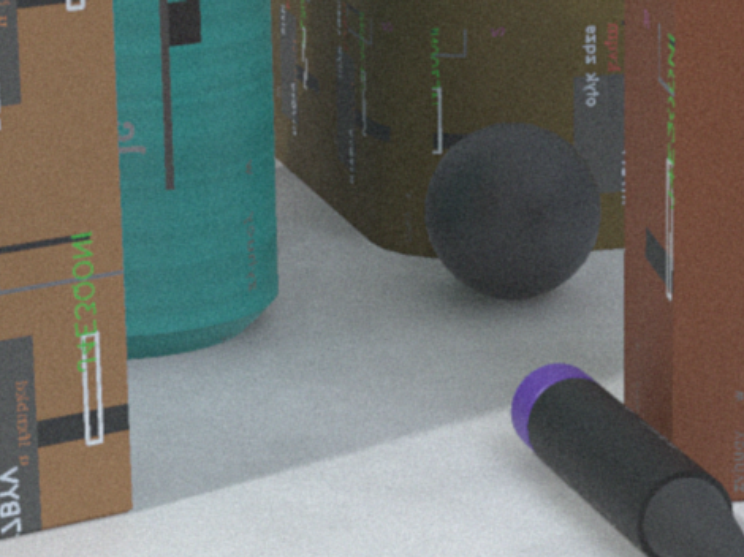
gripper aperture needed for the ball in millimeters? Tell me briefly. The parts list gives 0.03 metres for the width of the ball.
30 mm
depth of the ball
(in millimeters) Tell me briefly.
626 mm.
